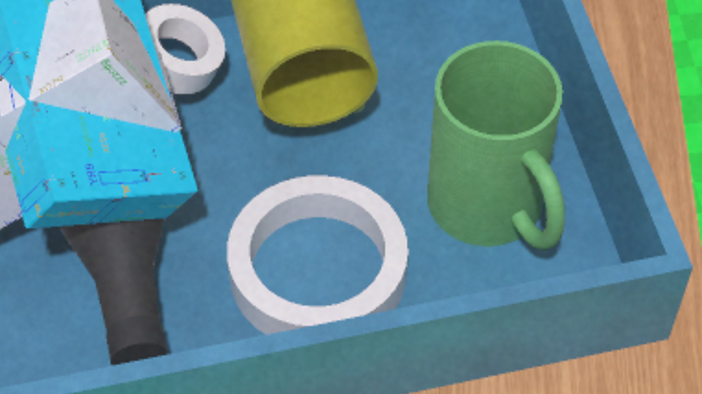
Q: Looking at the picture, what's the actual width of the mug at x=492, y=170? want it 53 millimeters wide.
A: I'd put it at 66 millimeters.
